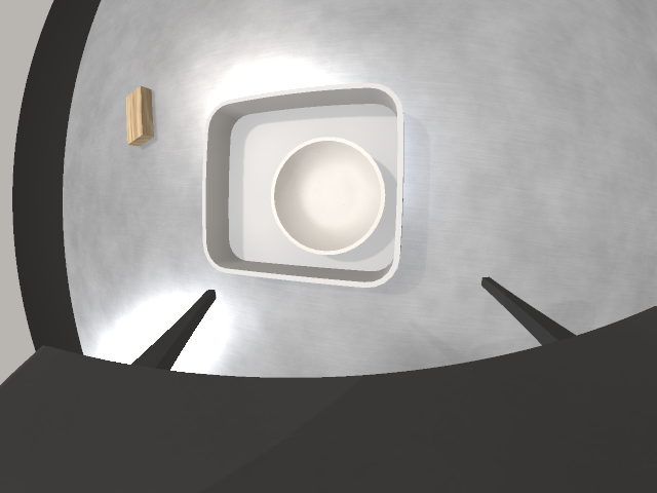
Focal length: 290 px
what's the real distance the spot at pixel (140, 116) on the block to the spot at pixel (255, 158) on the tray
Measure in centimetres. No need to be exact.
Approximately 17 centimeters
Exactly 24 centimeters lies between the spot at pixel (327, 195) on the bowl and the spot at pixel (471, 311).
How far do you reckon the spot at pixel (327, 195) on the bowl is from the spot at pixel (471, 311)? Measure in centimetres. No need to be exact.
24 centimeters
